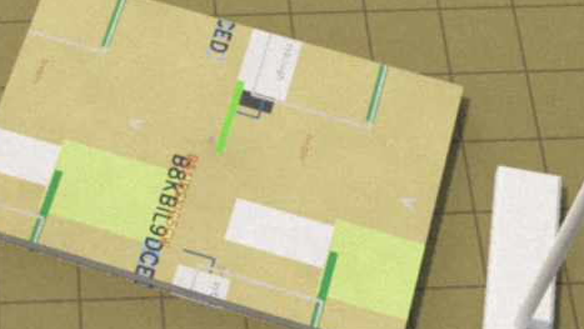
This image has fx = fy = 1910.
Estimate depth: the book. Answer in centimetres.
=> 91.5 cm
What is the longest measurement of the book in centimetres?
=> 21.3 cm
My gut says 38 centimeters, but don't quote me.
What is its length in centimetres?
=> 21.3 cm
